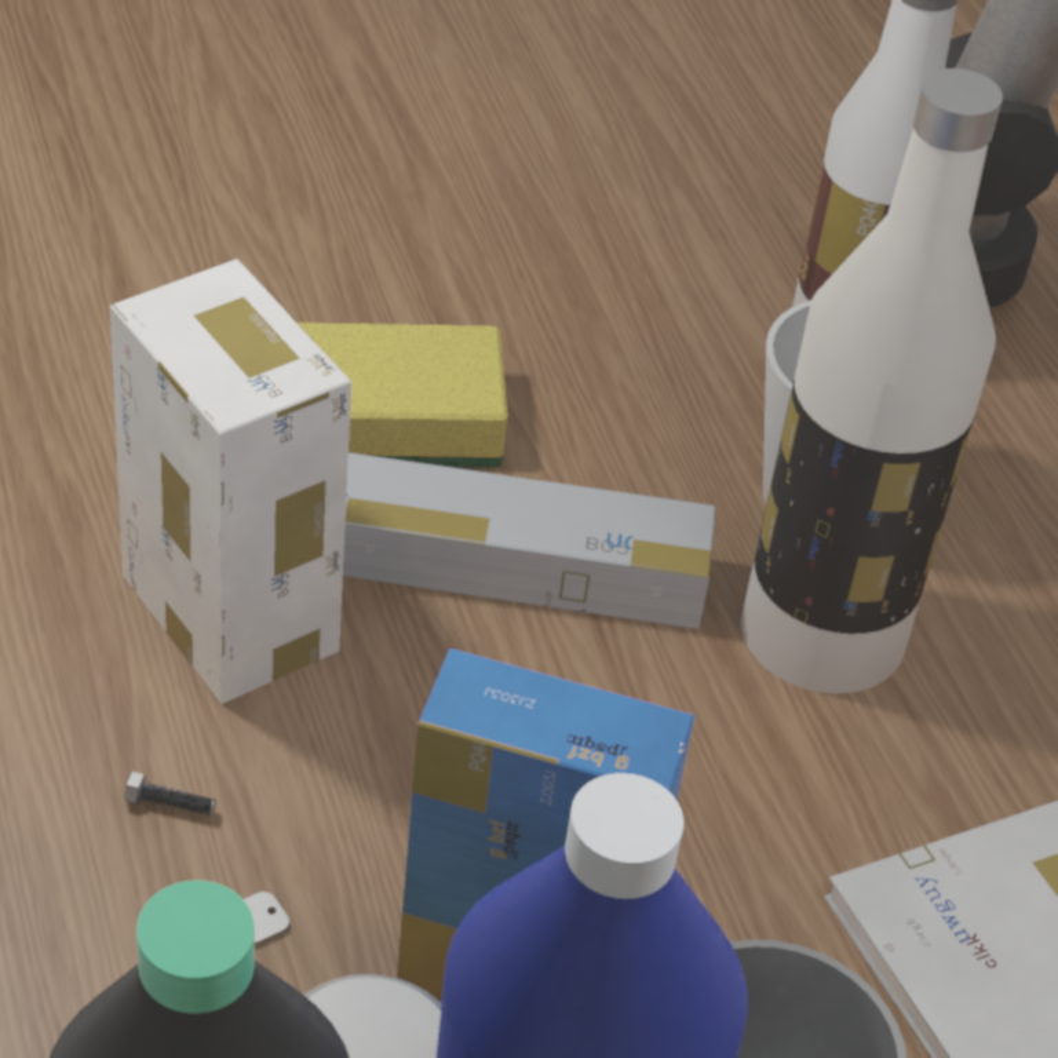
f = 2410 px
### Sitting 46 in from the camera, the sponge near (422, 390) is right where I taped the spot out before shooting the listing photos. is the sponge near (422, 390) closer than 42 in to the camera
No.

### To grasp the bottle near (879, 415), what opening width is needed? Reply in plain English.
For the bottle near (879, 415), the width is 3 in.

